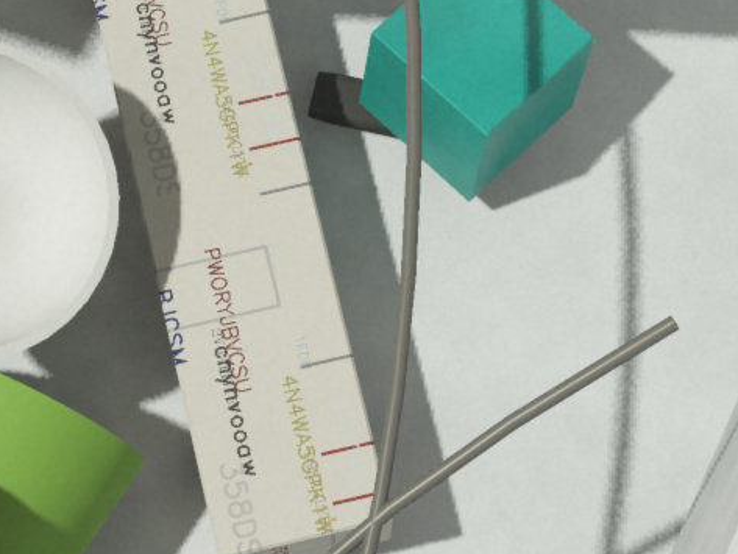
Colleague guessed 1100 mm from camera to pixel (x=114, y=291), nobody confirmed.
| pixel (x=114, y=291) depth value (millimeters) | 797 |
